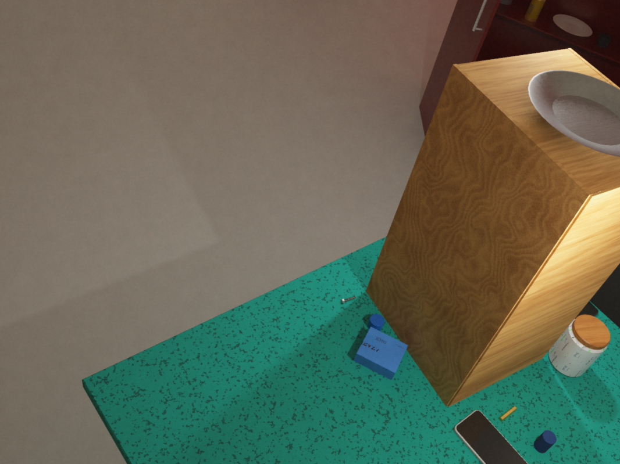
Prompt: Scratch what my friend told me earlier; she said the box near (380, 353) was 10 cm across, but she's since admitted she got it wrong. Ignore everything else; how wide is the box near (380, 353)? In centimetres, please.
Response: 8.4 centimetres

